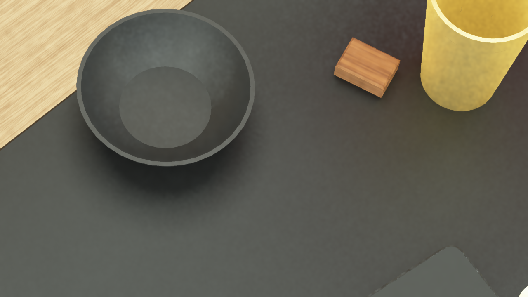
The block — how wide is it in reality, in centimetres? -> about 3.7 centimetres
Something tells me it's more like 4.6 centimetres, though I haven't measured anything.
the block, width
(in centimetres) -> about 3.7 centimetres
